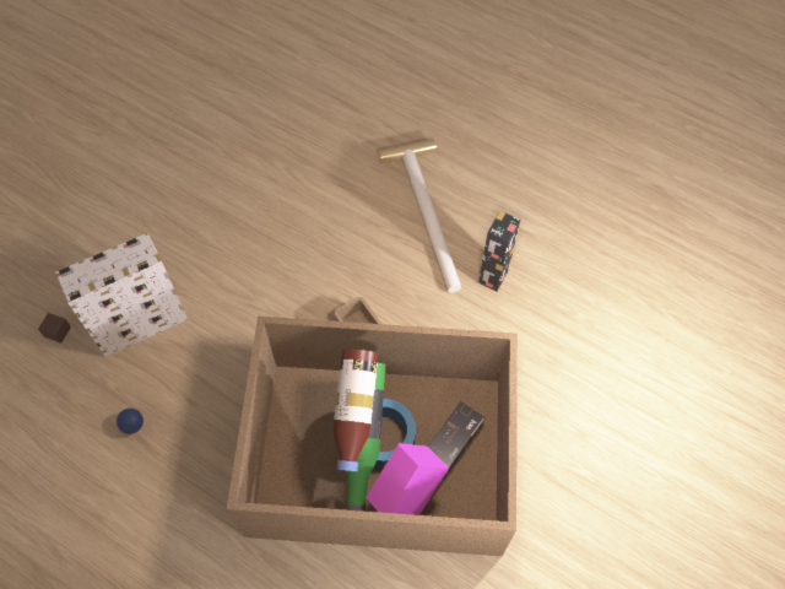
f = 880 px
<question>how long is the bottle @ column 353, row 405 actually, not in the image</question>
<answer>Around 0.17 meters, longest side.</answer>
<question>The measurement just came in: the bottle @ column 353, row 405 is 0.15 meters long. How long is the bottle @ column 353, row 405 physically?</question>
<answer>Using the given value, 0.15 meters.</answer>
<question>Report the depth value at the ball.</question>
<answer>The depth is 1.22 meters.</answer>
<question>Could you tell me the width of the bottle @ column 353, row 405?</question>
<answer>0.04 meters wide.</answer>
